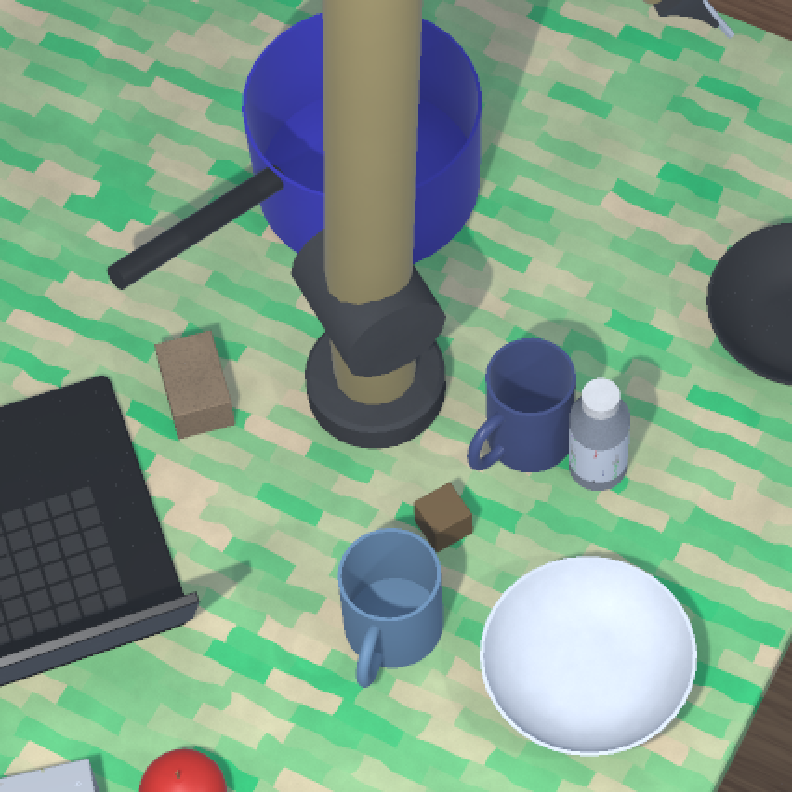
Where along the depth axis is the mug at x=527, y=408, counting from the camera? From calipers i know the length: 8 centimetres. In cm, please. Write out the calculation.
Actual size = 8.0 cm (your figure)
Edges: (515, 469), (533, 338)
Size in the image = √((533 − 515)² + (469 − 338)²) = 132 px
Focal length ≈ 2830 px
Distance = focal length × actual size ÷ size in the image = 2830 × 8.0 ÷ 132 = 171.5 cm
